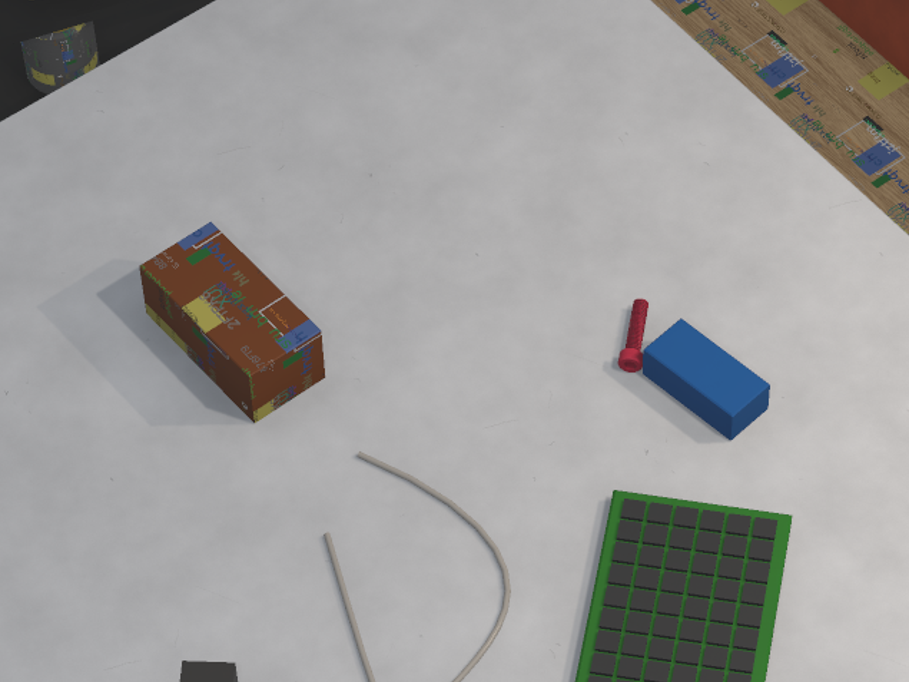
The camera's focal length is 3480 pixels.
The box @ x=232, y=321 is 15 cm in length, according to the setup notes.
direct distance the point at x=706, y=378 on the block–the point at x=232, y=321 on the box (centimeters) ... 36
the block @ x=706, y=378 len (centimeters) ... 10
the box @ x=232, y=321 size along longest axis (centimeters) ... 15
